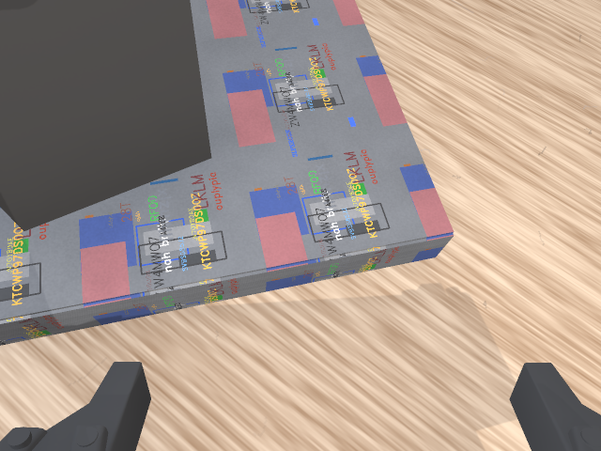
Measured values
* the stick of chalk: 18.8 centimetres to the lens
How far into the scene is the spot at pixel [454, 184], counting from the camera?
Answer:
18.7 centimetres
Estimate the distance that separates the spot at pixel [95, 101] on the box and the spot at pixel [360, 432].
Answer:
11.8 centimetres
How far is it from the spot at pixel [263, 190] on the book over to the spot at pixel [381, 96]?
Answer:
6.2 centimetres
